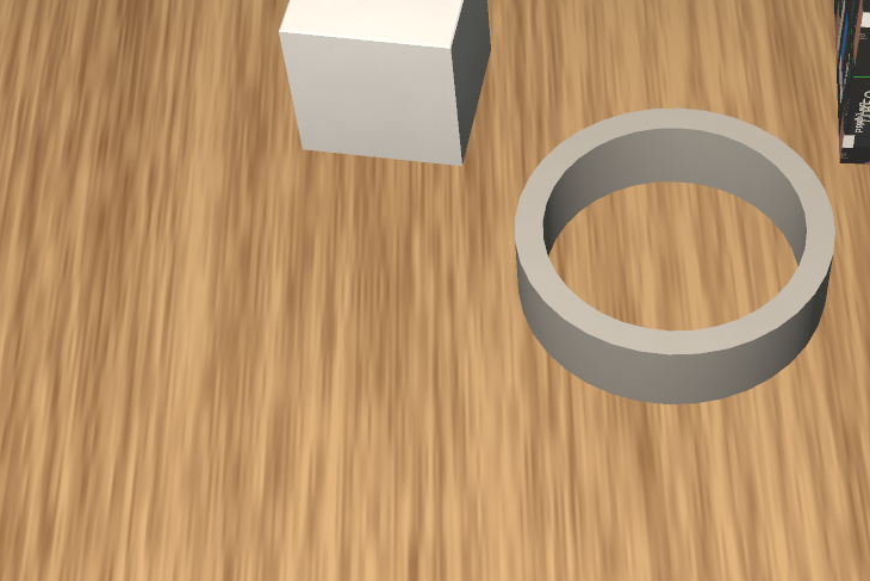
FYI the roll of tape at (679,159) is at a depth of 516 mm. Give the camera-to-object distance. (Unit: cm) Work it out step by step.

Depth: about 51.6 cm (your figure)
Answer: 51.6 cm
